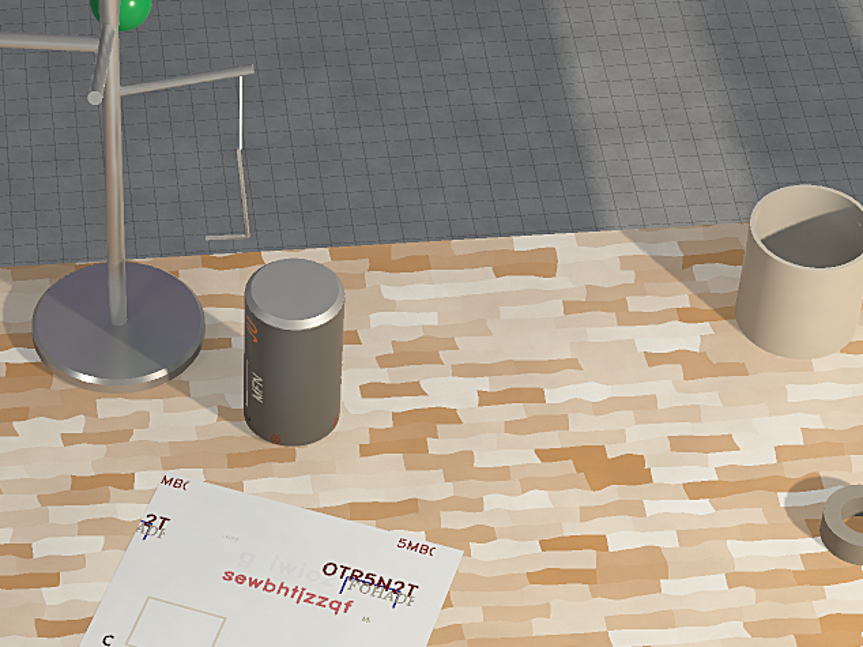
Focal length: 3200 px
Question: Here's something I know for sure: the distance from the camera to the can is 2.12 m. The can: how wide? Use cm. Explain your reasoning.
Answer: Distance: about 212.0 cm, as given
Edge pixels: (244, 352), (342, 352)
Size in the image = 342 - 244 = 98 px
Actual size = distance * size in the image / focal length = 212.0 * 98 / 3200 = 6.5 cm
